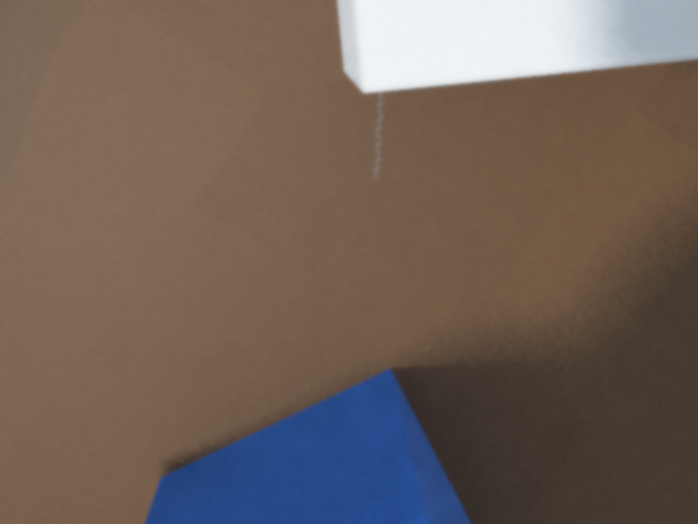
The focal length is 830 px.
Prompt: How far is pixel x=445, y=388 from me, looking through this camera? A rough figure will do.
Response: About 0.12 meters

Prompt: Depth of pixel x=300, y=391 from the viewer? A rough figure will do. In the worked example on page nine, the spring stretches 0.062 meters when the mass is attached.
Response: About 0.12 meters

